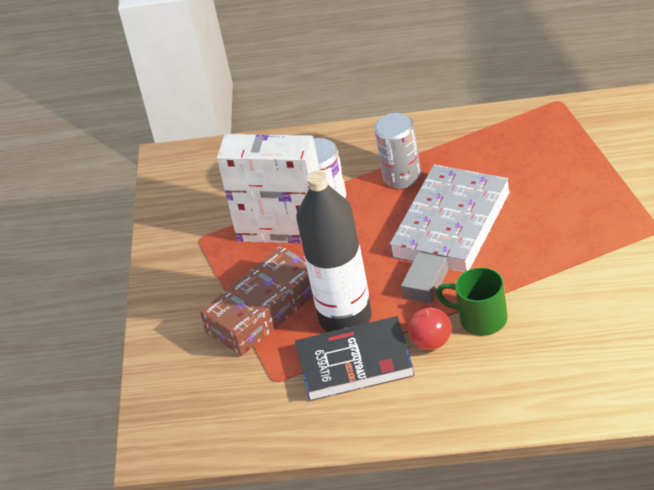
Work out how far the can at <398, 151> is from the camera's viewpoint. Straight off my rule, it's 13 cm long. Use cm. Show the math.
Physical span ≈ 13.0 cm (given)
Edge pixels: (391, 113), (403, 188)
Apparent span = sqrt((403 - 391)^2 + (188 - 113)^2) = 76 px
Focal length ≈ 2180 px
Distance from the camera = focal length * physical span / apparent span = 2180 * 13.0 / 76 = 372.9 cm
